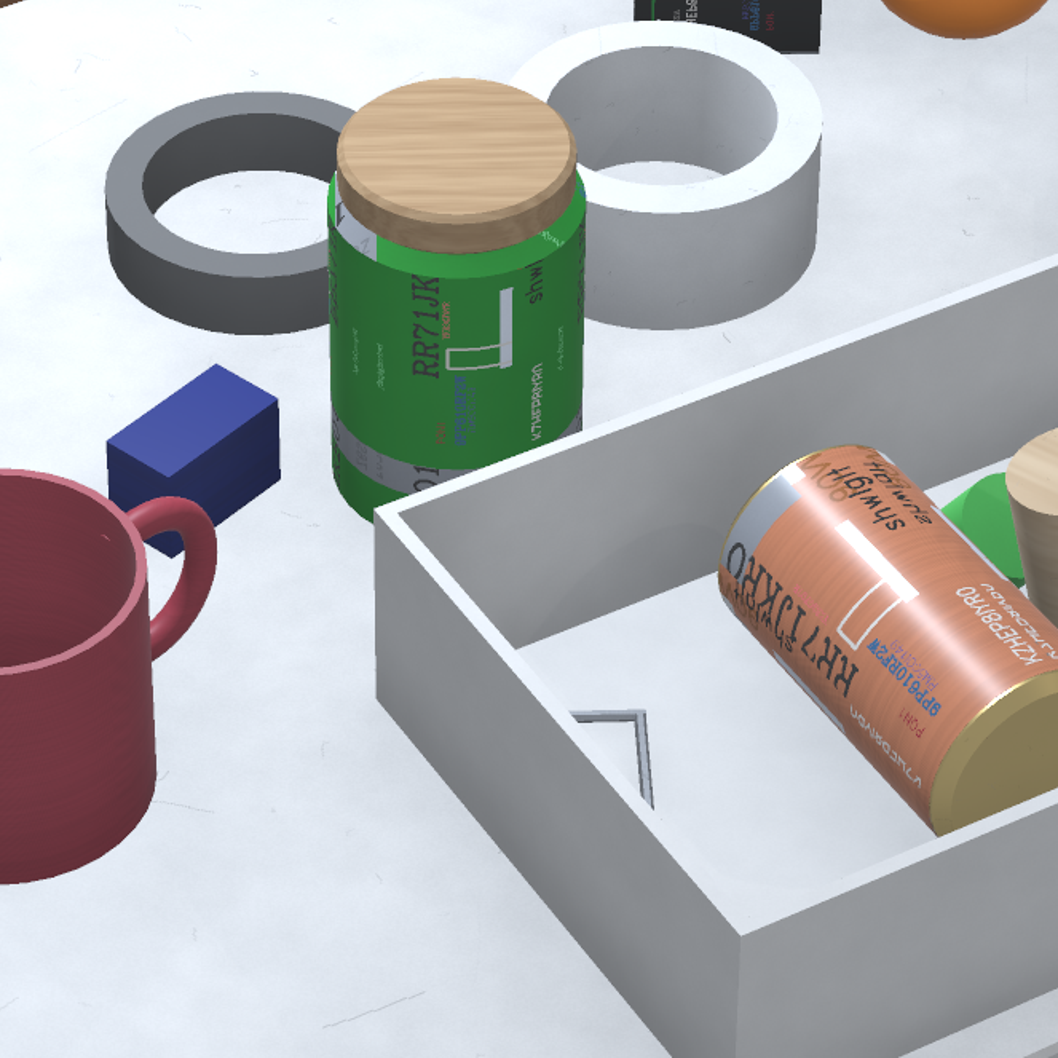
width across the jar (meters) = 0.08
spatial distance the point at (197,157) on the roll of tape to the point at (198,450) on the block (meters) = 0.18
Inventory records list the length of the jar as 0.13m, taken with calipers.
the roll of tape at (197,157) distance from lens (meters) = 1.99
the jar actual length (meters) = 0.13
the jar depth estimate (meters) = 1.77
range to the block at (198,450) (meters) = 1.83
